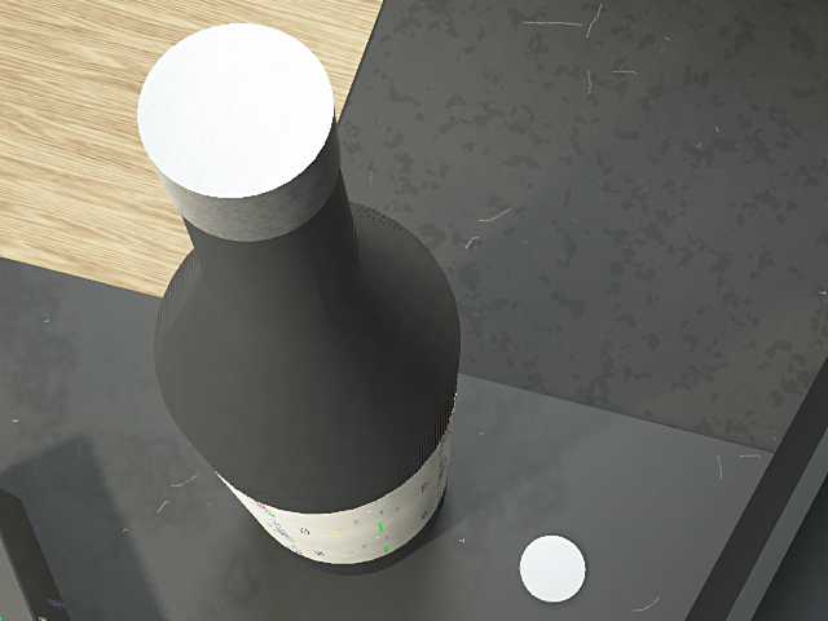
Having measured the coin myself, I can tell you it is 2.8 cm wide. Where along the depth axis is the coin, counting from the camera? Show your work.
Physical span ≈ 2.8 cm (as stated)
Endpoints: (520, 569), (585, 569)
Apparent span = 585 - 520 = 65 px
Focal length ≈ 1160 px
Distance = focal length * physical span / apparent span = 1160 * 2.8 / 65 = 50.0 cm
